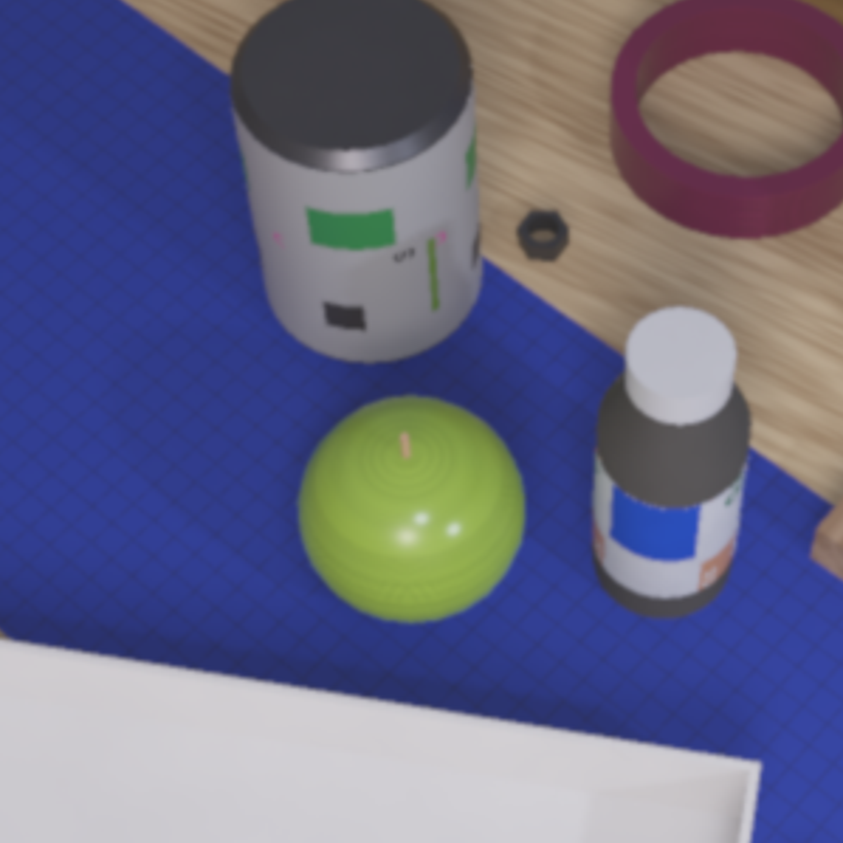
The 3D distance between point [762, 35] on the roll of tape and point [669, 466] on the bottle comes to 25 cm.
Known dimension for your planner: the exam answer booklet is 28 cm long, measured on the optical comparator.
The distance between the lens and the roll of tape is 82 cm.
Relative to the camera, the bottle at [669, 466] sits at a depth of 64 cm.
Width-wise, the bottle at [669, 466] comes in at 4 cm.
